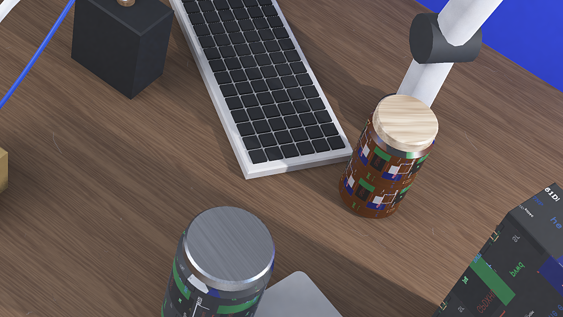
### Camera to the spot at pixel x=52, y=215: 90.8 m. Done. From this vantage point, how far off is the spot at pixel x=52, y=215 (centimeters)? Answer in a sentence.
About 90.8 cm, going by the photo. Is 90.8 m a typo?

